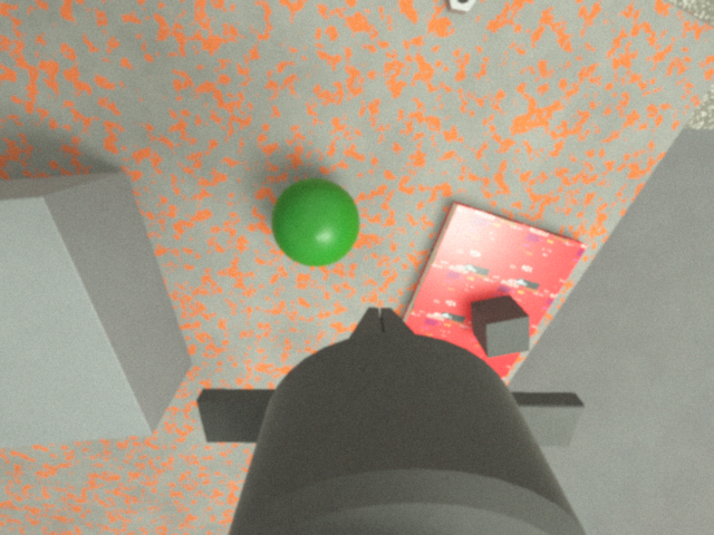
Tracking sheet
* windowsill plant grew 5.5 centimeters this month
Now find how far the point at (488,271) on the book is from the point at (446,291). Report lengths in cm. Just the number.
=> 4
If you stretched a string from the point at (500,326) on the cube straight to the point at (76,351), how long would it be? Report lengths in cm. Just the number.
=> 31.8
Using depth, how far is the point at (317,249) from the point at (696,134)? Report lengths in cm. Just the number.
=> 63.4
